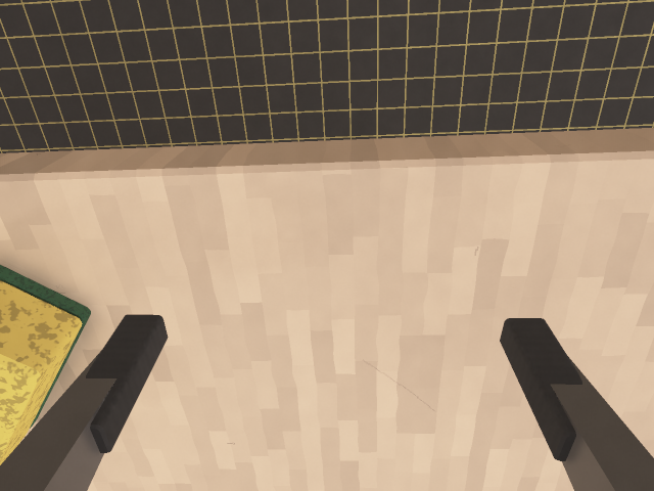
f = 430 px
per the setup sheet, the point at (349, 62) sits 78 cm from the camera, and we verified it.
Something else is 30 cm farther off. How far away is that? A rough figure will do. 108 cm
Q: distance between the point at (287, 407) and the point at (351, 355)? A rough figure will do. approx. 4 cm
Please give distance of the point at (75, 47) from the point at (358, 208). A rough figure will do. approx. 86 cm
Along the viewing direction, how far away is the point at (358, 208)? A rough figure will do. approx. 15 cm
